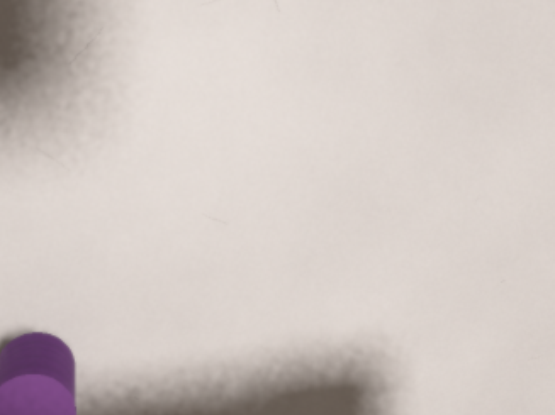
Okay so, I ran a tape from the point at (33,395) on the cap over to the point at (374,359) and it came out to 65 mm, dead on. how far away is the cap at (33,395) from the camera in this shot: 109 mm
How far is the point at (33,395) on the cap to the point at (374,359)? 65 mm
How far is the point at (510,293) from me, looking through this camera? 149 mm
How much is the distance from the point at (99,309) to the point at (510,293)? 80 mm
